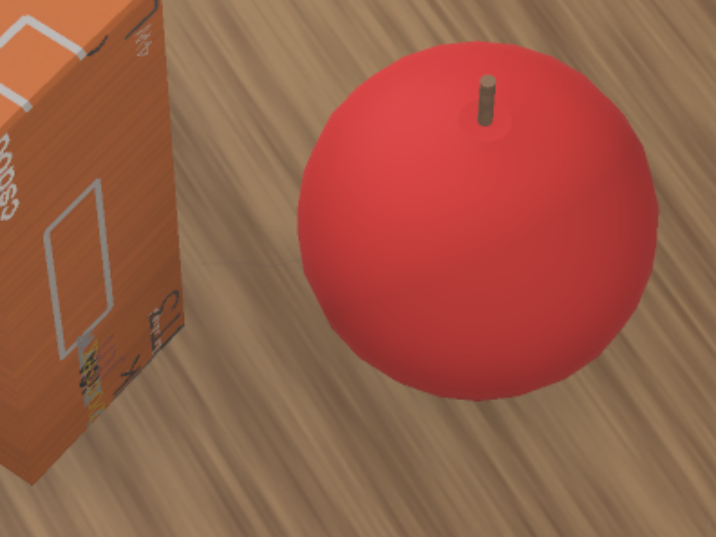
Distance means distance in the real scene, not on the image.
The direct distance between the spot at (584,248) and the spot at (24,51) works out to 9.8 cm.
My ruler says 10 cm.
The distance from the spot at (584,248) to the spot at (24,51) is 10 cm.
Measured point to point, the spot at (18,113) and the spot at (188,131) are 12 cm apart.
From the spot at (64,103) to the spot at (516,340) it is 8.9 cm.
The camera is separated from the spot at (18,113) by 43.3 cm.
